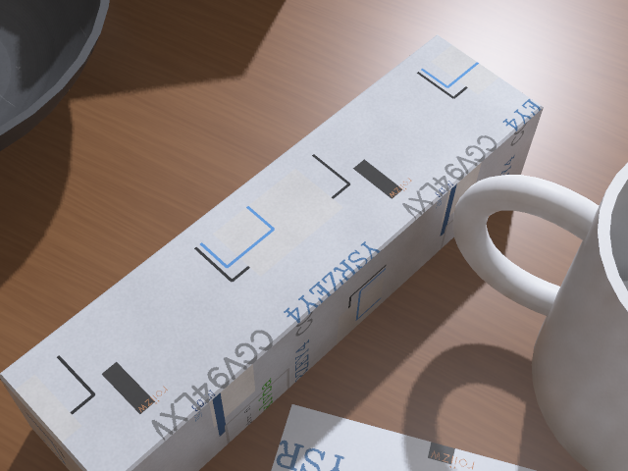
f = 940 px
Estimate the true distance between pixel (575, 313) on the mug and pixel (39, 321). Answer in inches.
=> 6.6 inches.
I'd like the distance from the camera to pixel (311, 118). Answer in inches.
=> 13.8 inches.
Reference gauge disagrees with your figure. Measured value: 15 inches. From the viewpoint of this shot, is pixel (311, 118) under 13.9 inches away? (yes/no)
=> No.
